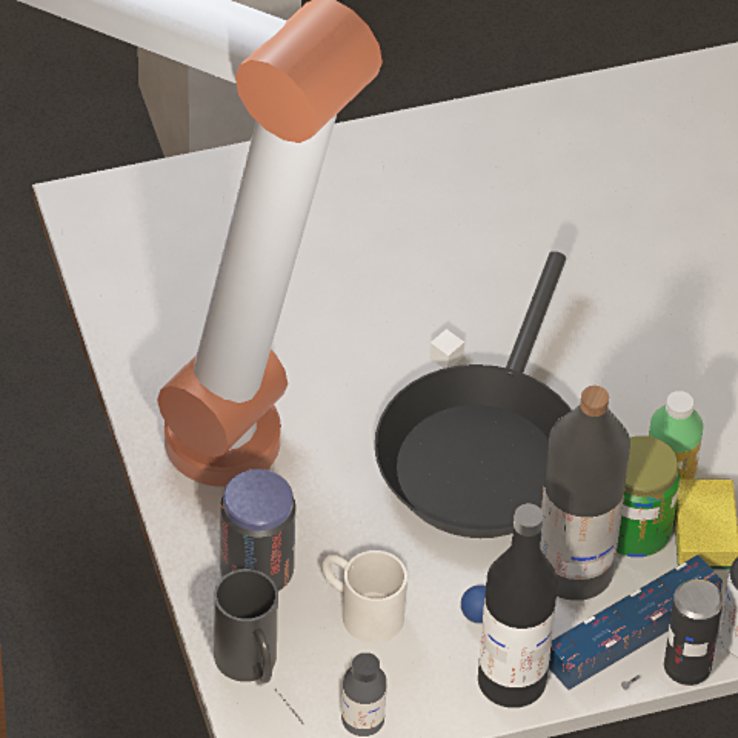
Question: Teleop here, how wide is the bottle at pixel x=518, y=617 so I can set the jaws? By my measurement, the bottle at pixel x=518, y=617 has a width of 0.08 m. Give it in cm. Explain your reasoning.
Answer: Physical span = 8.0 cm (as stated)
There's nothing to calculate: the width is 8.0 cm.
